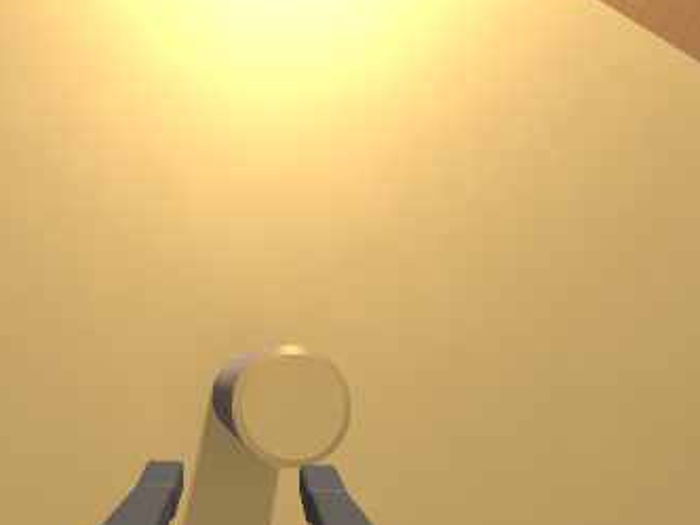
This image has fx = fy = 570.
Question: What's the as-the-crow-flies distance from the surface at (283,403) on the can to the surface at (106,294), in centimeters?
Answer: 17.5cm

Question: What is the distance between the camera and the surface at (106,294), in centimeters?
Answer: 34.9cm

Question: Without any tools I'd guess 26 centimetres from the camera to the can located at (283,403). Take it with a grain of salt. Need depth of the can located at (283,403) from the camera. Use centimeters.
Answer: 24cm

